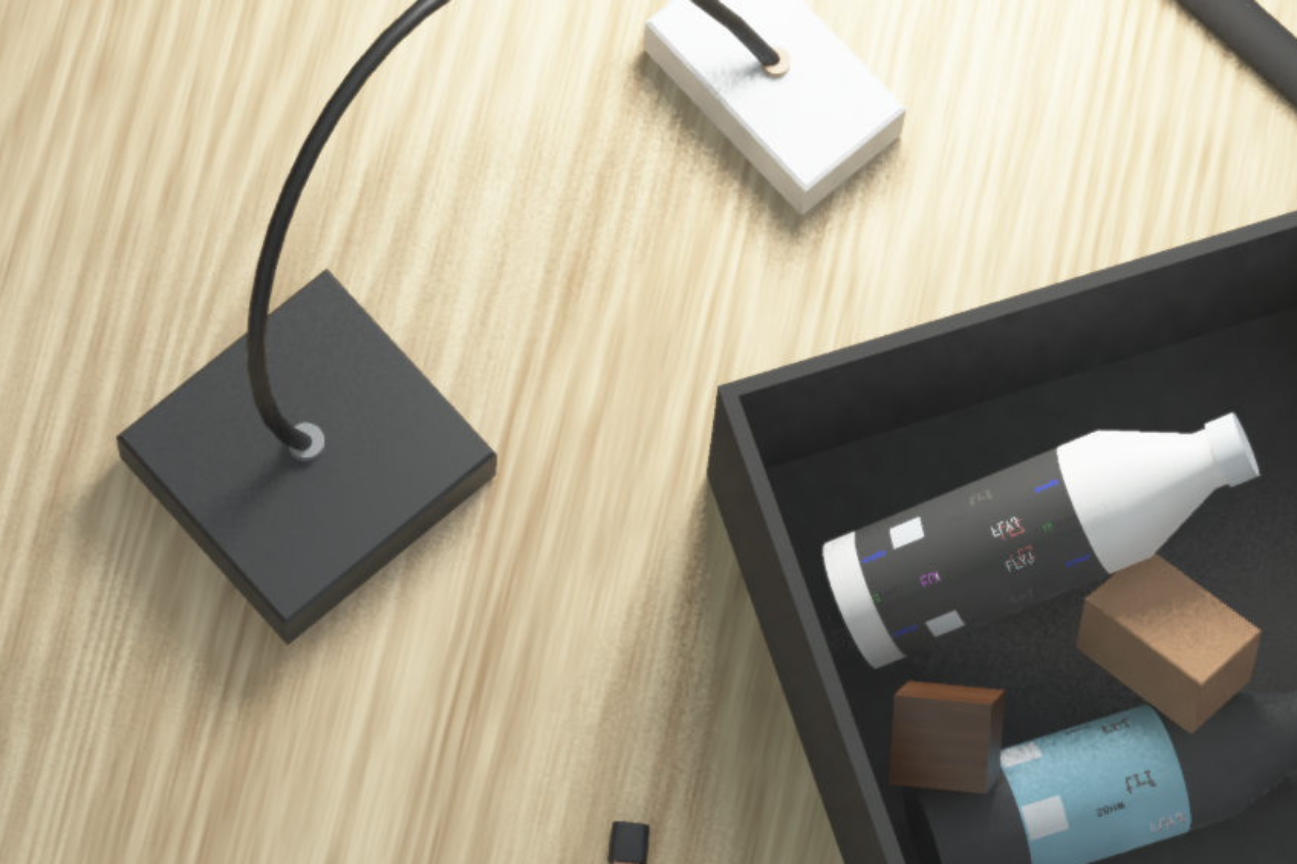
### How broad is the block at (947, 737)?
Approx. 0.05 meters.

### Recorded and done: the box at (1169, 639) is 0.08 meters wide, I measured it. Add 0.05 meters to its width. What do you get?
0.13 meters.

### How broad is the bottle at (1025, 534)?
Approx. 0.06 meters.

